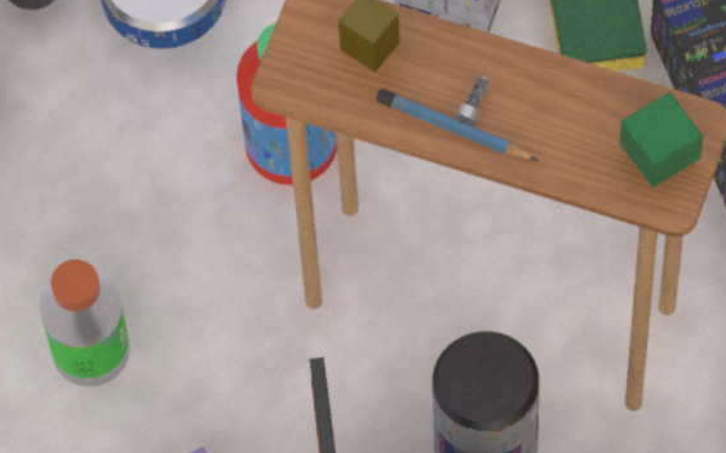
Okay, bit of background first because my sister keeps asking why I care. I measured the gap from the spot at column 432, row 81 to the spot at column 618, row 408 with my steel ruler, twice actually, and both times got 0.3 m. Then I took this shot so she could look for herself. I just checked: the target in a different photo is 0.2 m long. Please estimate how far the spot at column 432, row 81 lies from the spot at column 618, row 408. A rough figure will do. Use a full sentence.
The 3D distance between the spot at column 432, row 81 and the spot at column 618, row 408 comes to 0.3 m.
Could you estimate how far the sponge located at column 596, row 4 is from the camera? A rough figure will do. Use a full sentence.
The range from the camera to the sponge located at column 596, row 4 is 2.4 m.
